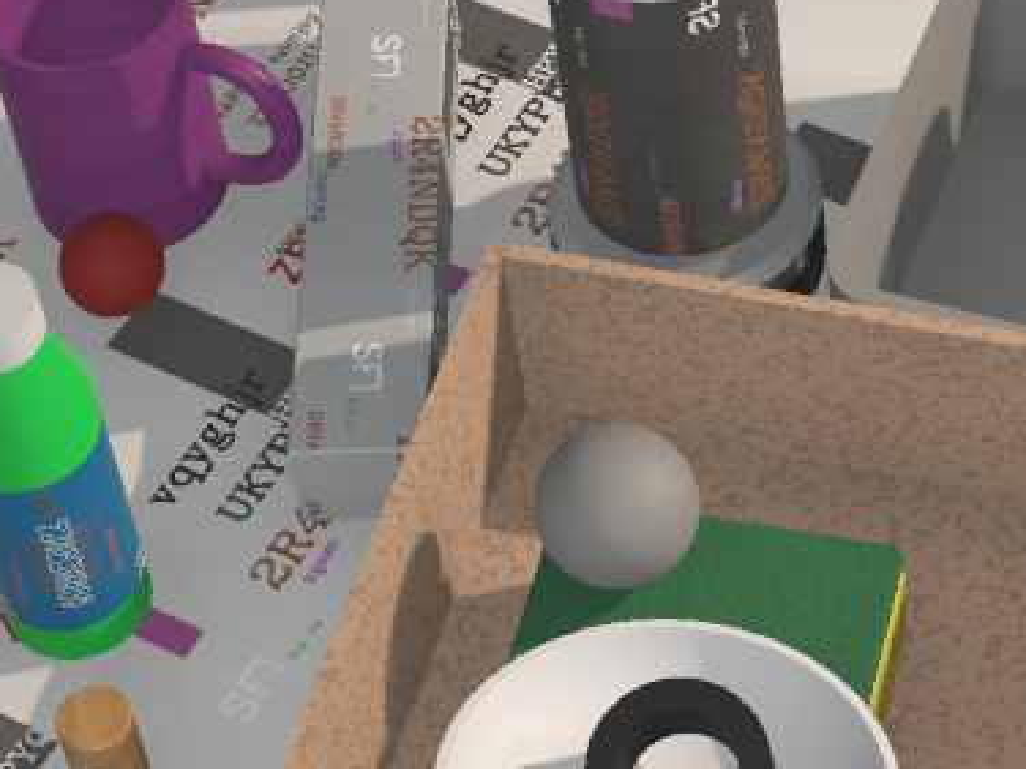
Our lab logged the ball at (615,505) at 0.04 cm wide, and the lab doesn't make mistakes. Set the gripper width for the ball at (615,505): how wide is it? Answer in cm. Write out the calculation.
0.04 cm can't be right, so I'll go by the picture.
Depth ≈ 107.1 cm
Edges: (536, 505), (697, 505)
Size in pixels = 697 - 536 = 161 px
Focal length ≈ 3890 px
Physical size = depth * size in pixels / focal length = 107.1 * 161 / 3890 = 4.4 cm
